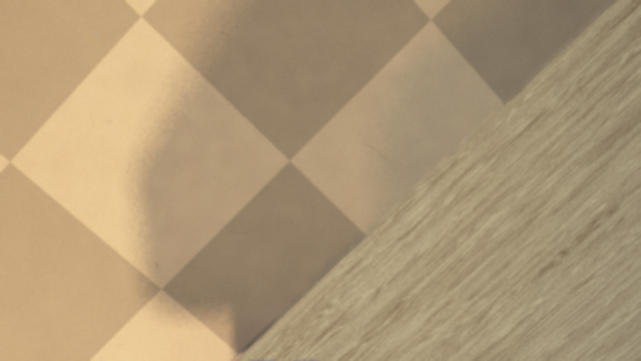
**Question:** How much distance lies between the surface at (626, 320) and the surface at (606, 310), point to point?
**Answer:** ~59 millimeters

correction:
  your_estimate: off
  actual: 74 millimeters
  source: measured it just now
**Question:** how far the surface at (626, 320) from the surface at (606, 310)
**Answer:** 74 millimeters

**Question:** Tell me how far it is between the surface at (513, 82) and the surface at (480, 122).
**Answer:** ~16 millimeters

